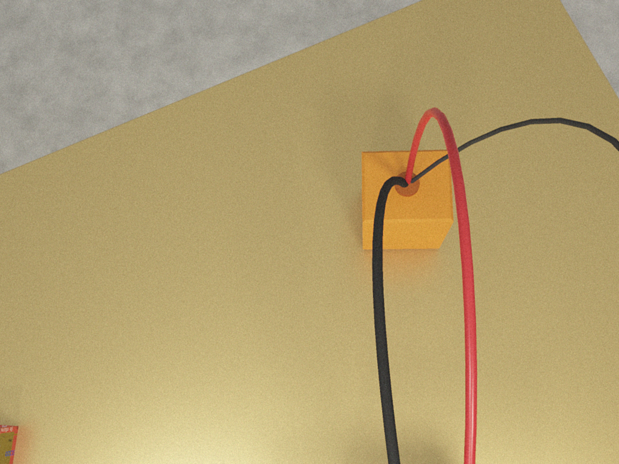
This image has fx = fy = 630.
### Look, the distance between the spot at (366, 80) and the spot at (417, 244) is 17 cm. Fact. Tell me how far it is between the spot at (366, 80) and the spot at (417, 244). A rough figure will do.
The stated value is 17 cm.

